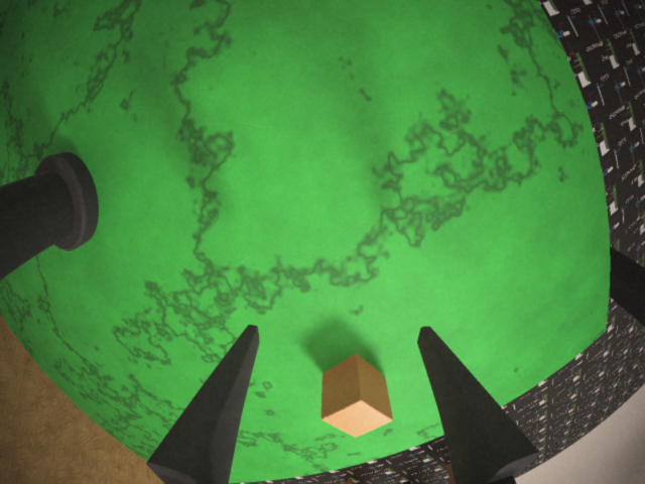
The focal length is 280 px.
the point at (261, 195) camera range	18.5 cm
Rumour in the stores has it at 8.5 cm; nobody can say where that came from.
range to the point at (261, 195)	18.5 cm
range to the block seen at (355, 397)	19.1 cm
